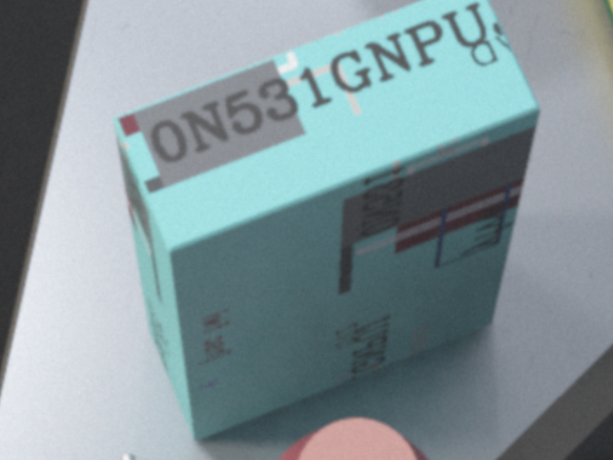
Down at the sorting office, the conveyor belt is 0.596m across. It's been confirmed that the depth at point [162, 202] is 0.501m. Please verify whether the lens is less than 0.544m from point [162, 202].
Yes.

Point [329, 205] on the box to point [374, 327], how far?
Approx. 0.091m.

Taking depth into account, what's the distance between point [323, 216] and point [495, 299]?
Approx. 0.109m.

